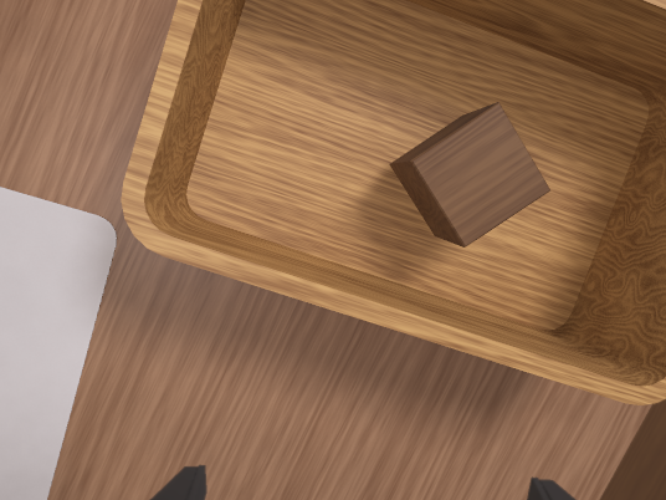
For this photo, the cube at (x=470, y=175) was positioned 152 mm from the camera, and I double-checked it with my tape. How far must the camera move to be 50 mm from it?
102 mm
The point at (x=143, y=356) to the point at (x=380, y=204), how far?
approximately 110 mm
